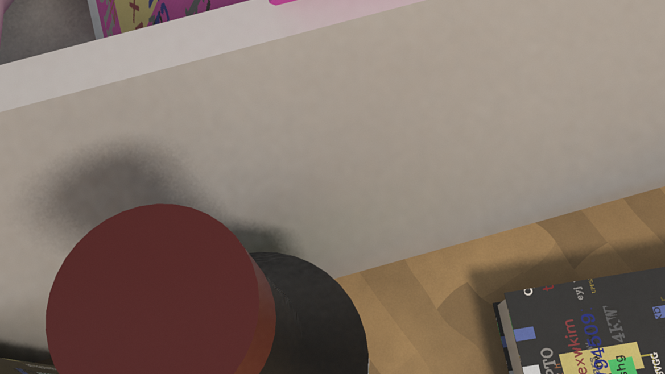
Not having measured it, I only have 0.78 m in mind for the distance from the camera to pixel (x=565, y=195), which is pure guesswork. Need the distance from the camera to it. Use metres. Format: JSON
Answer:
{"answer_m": 0.29}
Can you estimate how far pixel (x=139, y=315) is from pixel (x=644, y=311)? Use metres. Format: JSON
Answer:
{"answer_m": 0.25}
